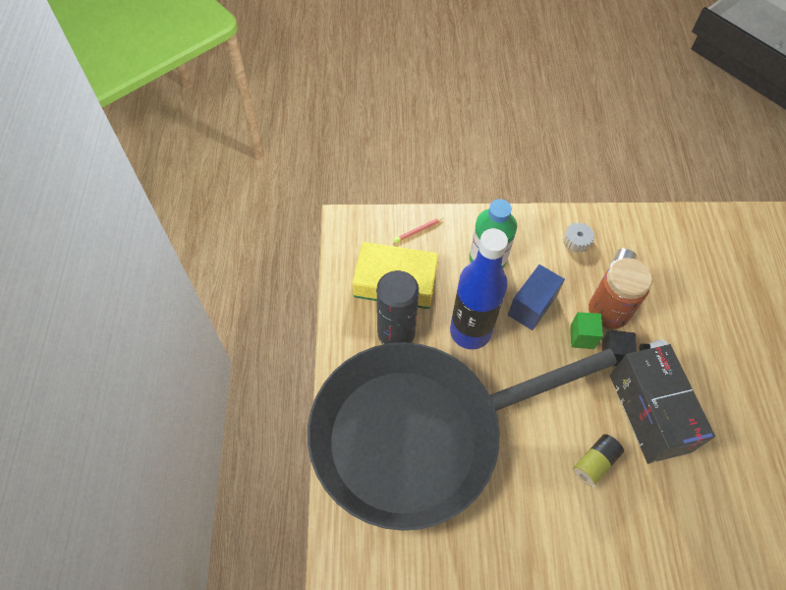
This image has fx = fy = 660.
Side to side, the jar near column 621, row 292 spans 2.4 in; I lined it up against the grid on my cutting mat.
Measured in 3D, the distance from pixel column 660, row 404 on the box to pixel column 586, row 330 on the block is 5.7 in.
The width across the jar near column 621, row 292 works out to 2.4 in.
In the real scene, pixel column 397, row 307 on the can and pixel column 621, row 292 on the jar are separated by 12.3 in, point to point.
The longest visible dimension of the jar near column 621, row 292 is 4.2 in.
